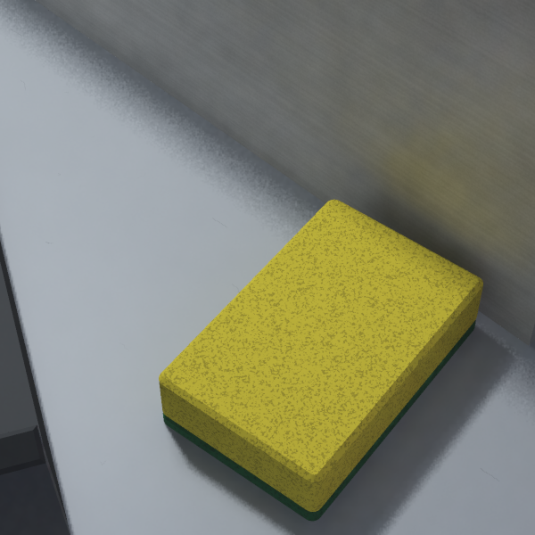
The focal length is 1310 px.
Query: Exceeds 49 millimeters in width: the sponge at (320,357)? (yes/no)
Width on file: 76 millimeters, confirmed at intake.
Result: Yes
